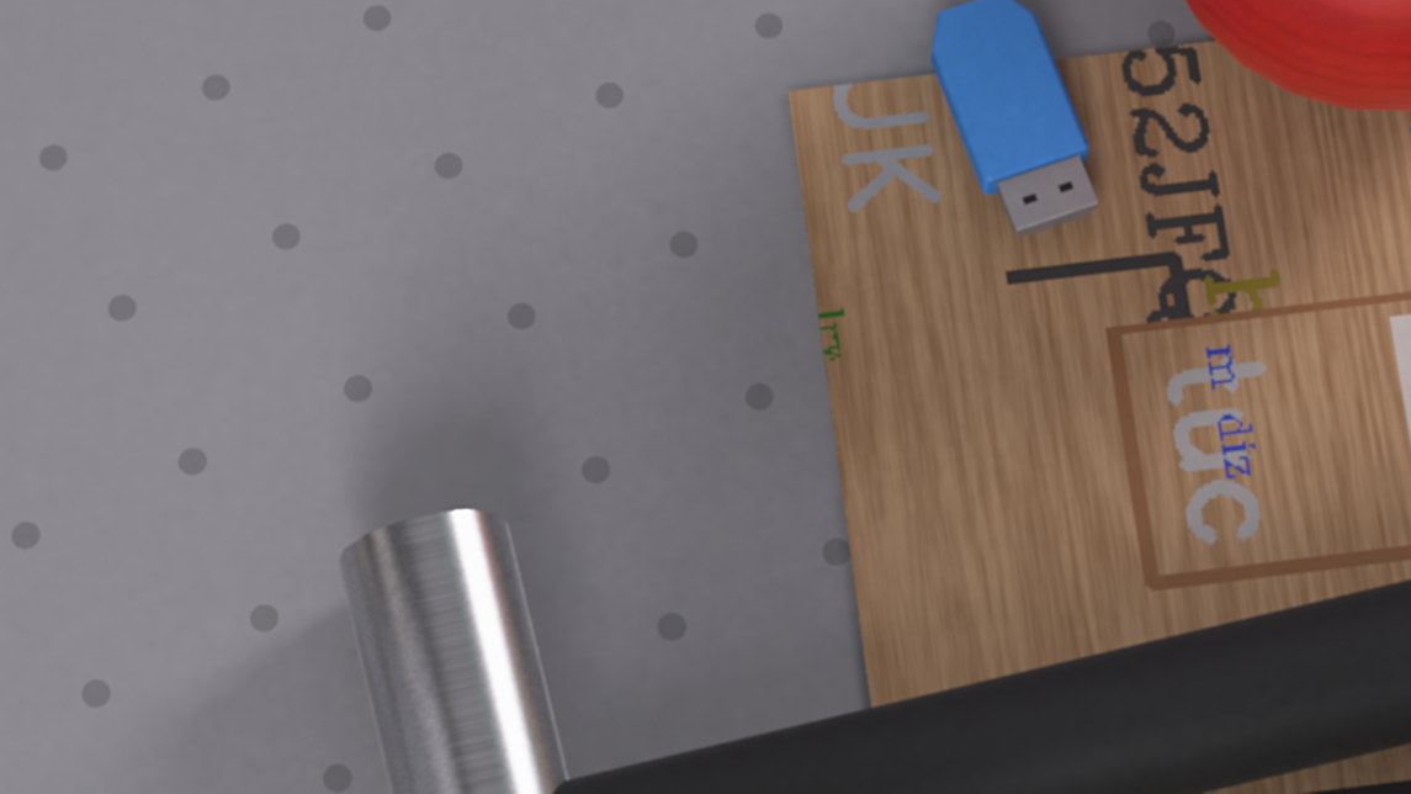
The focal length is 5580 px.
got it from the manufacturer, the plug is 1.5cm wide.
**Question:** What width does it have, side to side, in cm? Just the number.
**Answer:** 1.5

